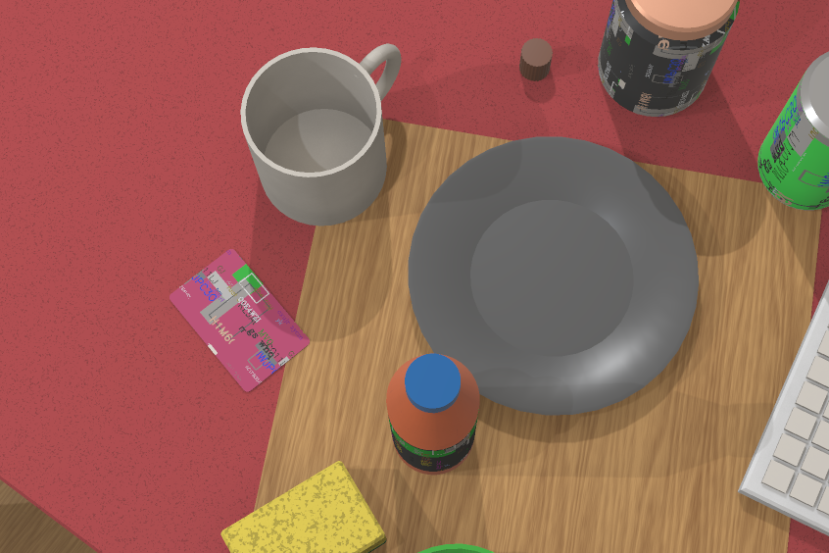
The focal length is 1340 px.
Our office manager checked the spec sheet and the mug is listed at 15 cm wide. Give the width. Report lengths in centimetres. 15 cm.
